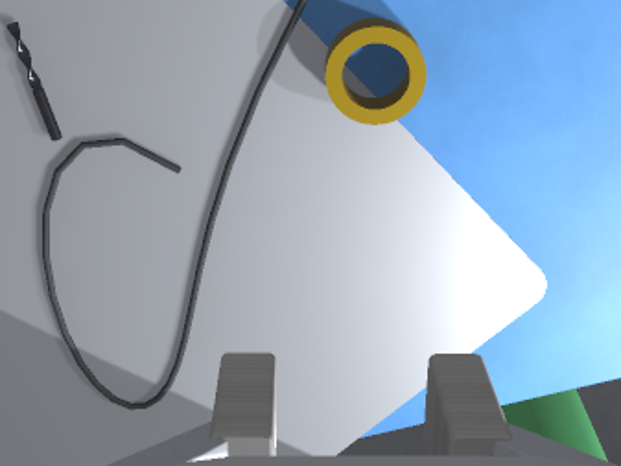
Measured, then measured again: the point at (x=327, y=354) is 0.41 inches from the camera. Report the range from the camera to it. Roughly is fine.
Roughly 21 inches. The 0.41 inches figure must have the wrong number or unit.
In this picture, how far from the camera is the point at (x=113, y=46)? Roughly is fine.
18 inches
